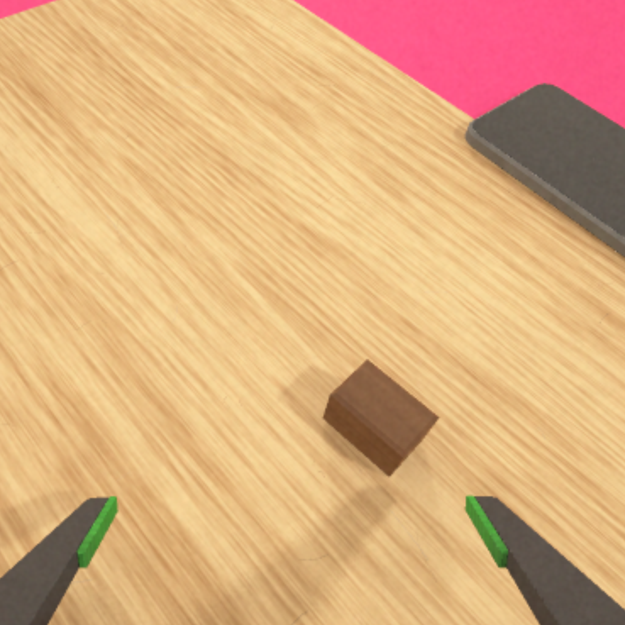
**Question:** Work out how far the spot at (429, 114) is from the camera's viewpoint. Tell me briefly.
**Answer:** 12.4 in, roughly.

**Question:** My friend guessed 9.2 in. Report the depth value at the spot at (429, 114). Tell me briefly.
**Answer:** Roughly 12.4 in from the viewpoint.

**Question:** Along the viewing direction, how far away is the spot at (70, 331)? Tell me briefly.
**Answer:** About 8.3 in.

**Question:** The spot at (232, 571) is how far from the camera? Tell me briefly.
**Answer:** Roughly 6.6 in.

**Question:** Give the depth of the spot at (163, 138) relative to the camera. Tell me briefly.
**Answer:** 11.1 in from the camera.

